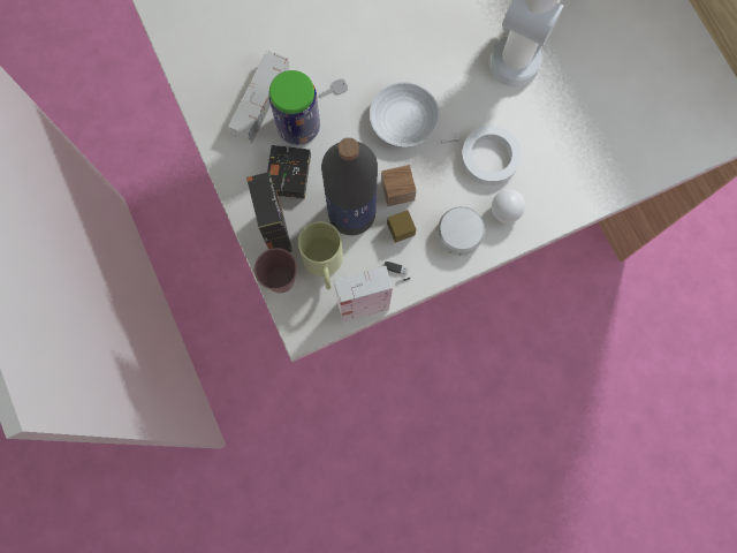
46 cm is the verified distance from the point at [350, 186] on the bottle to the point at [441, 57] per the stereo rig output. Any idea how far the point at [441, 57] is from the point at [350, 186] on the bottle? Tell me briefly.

Based on your figure, 46 cm.

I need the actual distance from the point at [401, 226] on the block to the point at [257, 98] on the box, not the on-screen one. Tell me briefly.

36 cm

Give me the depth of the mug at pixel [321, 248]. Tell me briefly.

Depth: 139.5 cm.

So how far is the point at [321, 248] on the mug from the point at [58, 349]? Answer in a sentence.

I get 48 cm.

